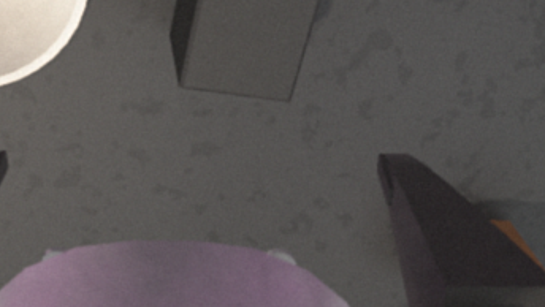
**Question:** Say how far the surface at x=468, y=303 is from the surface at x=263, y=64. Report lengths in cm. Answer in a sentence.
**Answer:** Taking depth into account, the surface at x=468, y=303 and the surface at x=263, y=64 are 14.4 centimetres apart.

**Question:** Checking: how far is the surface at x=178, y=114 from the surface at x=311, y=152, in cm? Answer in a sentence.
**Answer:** The segment joining the surface at x=178, y=114 and the surface at x=311, y=152 has a length of 6.3 centimetres.

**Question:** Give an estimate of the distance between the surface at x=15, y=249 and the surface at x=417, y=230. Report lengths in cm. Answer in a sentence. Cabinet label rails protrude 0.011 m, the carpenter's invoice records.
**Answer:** Measured in 3D, the distance from the surface at x=15, y=249 to the surface at x=417, y=230 is 23.8 centimetres.

